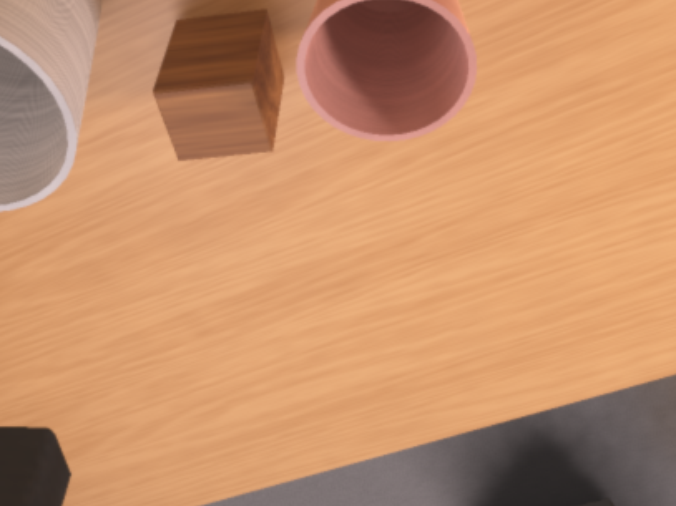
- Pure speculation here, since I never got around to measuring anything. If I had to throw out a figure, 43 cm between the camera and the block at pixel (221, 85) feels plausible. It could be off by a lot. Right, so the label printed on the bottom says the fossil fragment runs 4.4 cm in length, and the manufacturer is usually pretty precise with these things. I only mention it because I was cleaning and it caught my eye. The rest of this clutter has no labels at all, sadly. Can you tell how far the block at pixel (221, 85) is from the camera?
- 37 cm
